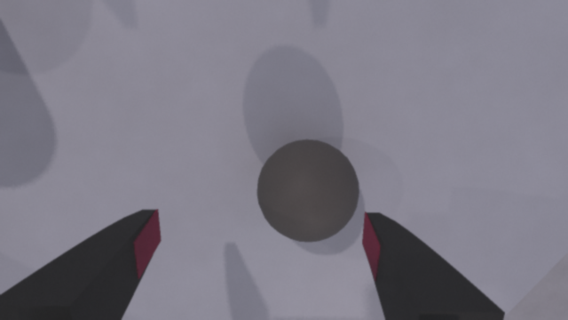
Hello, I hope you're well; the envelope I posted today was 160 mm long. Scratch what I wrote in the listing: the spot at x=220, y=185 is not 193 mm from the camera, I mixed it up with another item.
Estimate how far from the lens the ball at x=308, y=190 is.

196 mm from the camera.

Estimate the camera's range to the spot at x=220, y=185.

It's about 254 mm away.

